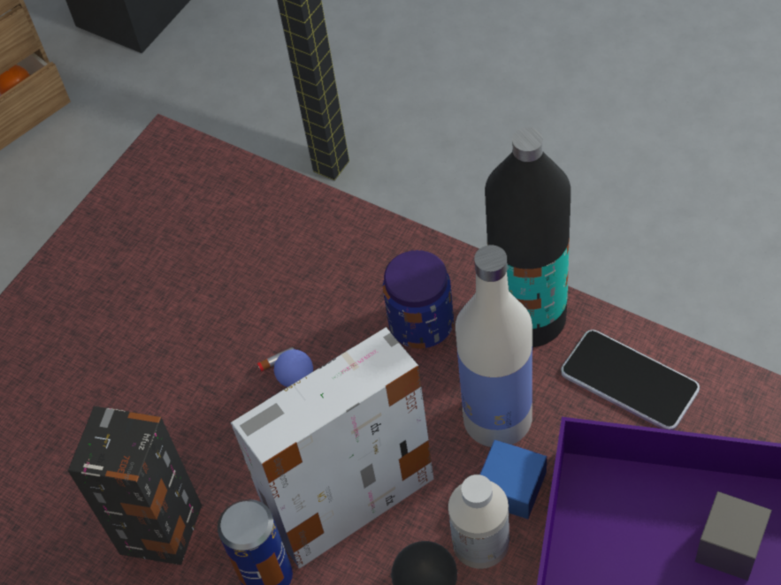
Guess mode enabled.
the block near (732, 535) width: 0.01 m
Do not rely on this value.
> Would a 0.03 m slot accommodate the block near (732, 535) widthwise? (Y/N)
N.
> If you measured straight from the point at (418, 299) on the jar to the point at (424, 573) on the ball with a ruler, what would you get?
0.31 m.
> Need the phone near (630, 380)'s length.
0.14 m.
